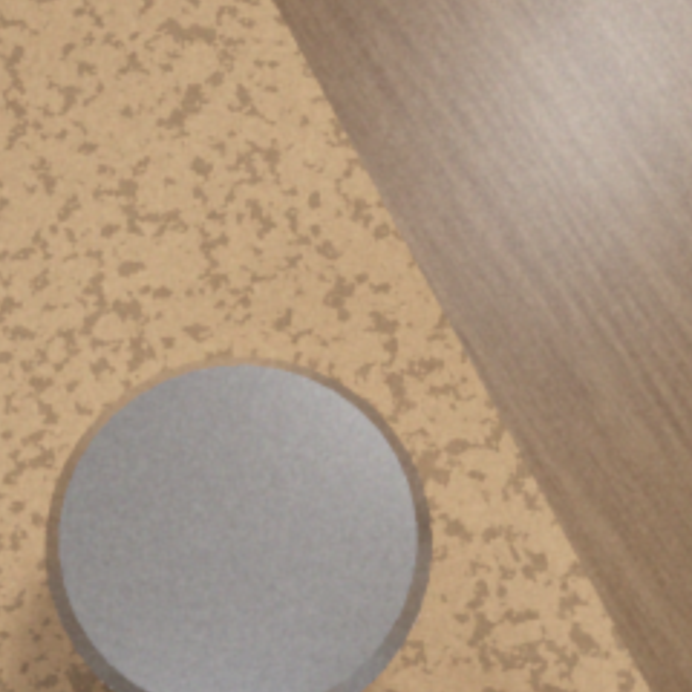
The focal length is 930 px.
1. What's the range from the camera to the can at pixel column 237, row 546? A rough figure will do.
8 inches
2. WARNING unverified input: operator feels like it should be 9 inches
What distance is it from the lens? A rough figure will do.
8 inches
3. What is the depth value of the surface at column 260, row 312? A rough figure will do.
10 inches
